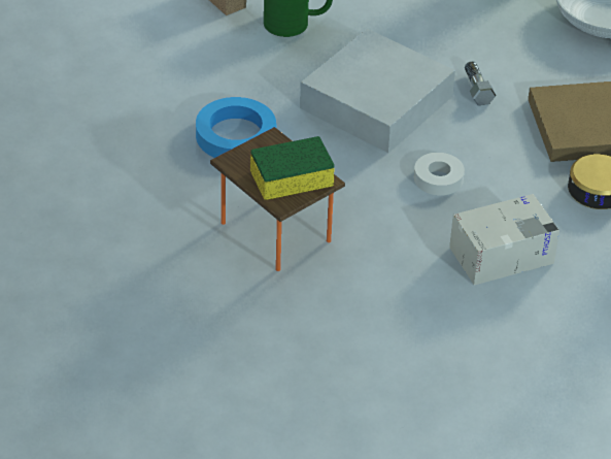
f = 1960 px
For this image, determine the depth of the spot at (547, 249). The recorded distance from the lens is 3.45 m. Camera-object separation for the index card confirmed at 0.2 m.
3.45 m
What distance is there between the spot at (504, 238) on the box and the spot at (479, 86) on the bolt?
0.47 m
